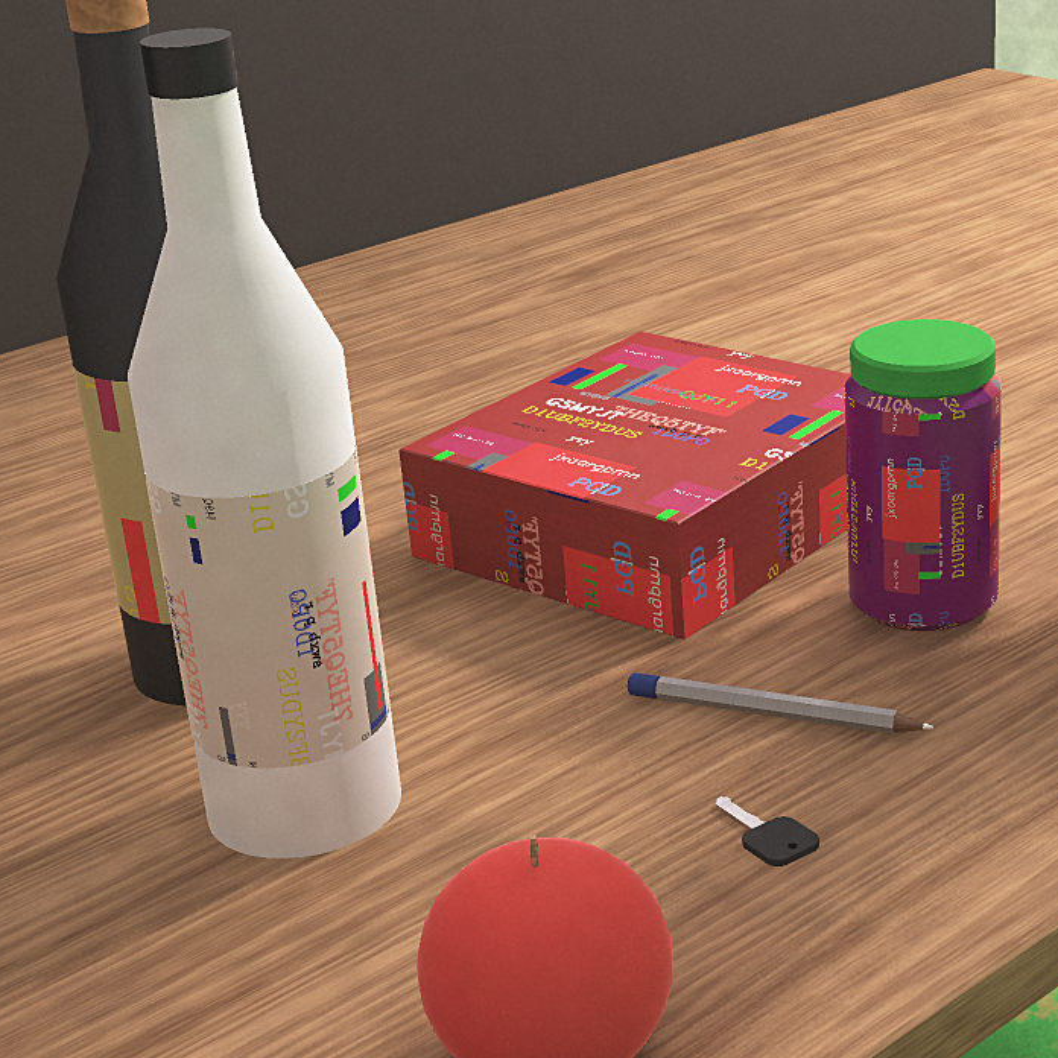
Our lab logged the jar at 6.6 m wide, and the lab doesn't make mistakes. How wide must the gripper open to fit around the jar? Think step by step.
6.6 m can't be right, so I'll go by the picture.
Distance ≈ 89.7 cm
Endpoints: (847, 475), (999, 475)
Size in pixels = 999 − 847 = 152 px
Focal length ≈ 2070 px
Real size = distance × size in pixels ÷ focal length = 89.7 × 152 ÷ 2070 = 6.6 cm
